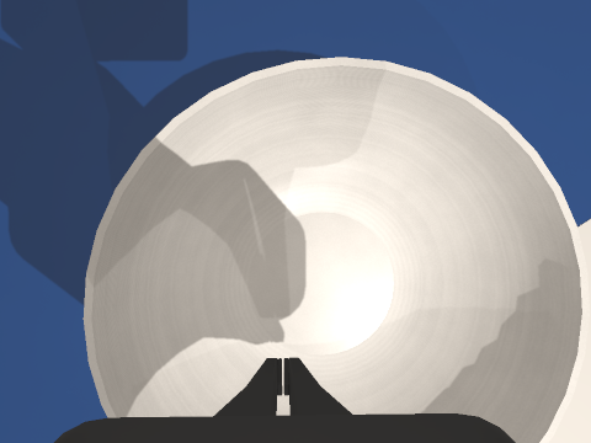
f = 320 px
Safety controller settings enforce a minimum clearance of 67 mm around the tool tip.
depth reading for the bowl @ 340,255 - 172 mm
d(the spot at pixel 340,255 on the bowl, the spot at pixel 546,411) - 103 mm
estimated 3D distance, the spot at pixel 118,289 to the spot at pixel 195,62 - 121 mm
